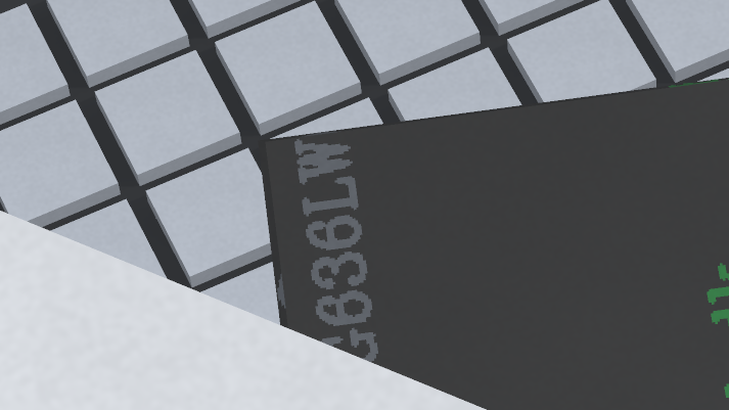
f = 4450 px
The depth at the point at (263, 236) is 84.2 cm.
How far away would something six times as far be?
Going by the figure you gave, it's 505.2 cm.
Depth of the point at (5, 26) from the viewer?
That's 87.2 cm.
